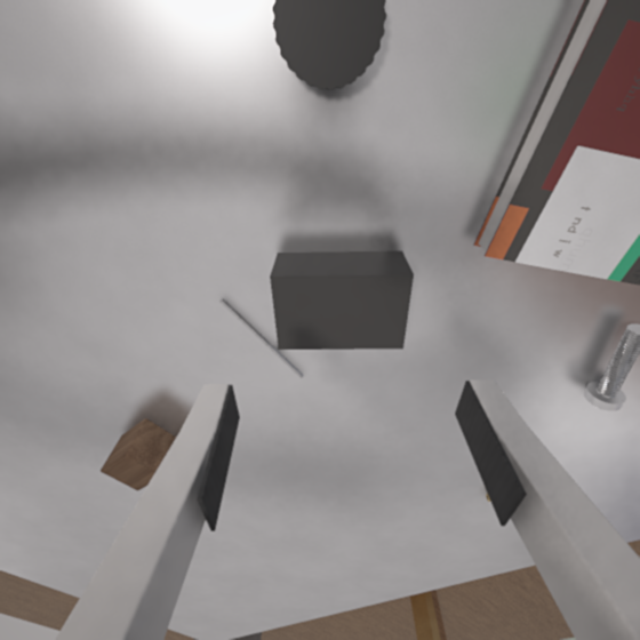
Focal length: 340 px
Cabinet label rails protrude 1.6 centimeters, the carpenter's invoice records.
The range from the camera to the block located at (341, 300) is 18 centimeters.
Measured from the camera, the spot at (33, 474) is 34 centimeters away.
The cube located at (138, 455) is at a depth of 27 centimeters.
